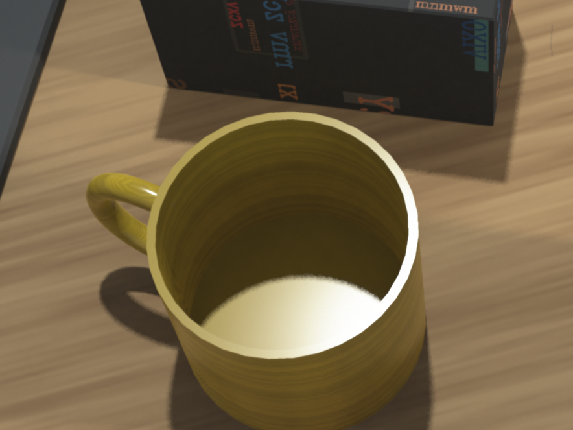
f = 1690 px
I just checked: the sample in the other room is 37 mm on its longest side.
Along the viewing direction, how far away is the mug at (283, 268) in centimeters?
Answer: around 64.3 cm
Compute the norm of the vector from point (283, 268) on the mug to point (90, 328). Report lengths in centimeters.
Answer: around 7.7 cm
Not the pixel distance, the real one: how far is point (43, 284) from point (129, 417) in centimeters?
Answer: around 6.7 cm
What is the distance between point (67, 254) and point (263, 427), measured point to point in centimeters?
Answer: around 10.9 cm
